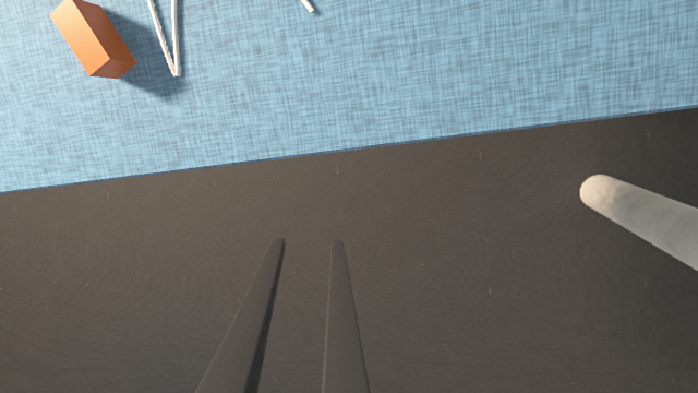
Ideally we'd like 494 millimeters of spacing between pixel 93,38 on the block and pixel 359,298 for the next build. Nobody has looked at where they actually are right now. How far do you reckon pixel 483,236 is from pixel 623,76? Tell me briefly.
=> ~905 millimeters
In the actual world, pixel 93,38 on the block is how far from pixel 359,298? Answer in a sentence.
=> They're about 1055 millimeters apart.
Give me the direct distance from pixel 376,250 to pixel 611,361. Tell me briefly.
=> Approximately 738 millimeters.
